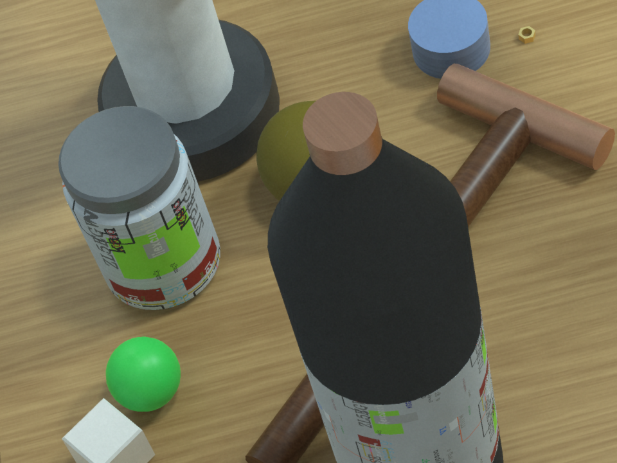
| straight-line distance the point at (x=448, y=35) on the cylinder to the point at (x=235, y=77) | 13.7 cm |
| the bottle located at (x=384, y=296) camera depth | 70.6 cm |
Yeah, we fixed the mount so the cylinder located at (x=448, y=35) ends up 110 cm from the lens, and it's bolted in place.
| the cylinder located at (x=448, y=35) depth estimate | 110 cm |
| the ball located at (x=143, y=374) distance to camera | 97.6 cm |
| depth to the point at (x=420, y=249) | 73 cm |
